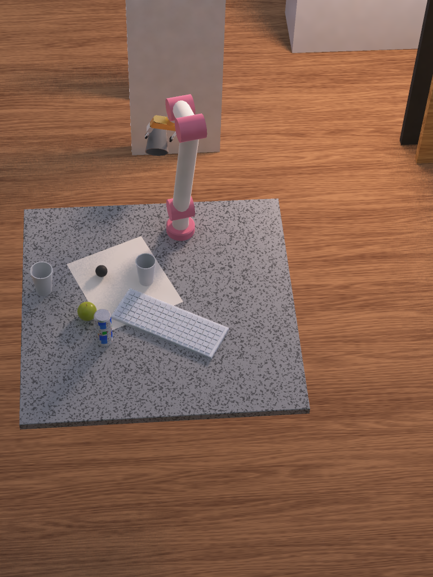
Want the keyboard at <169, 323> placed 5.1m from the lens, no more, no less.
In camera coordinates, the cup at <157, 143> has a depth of 4.2m.
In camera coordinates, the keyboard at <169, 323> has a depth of 3.9m.
